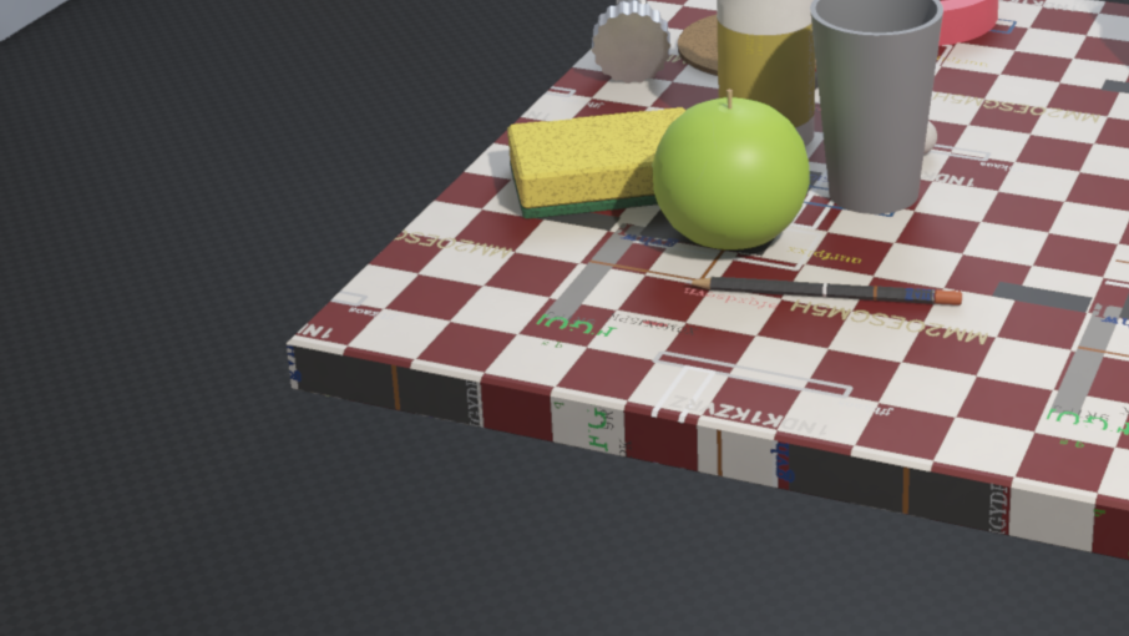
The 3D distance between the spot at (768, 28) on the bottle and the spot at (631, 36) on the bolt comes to 13.8 centimetres.
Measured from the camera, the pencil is 113.3 centimetres away.
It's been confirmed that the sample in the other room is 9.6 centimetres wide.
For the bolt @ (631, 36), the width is 5 centimetres.
